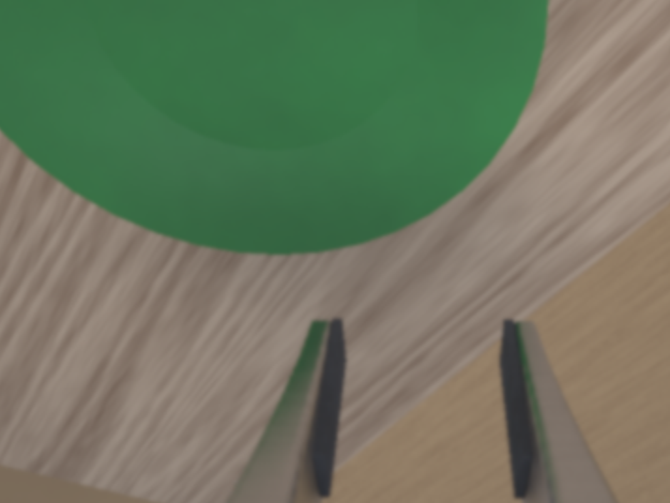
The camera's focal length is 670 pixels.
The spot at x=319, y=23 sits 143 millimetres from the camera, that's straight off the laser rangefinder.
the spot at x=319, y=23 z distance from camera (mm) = 143
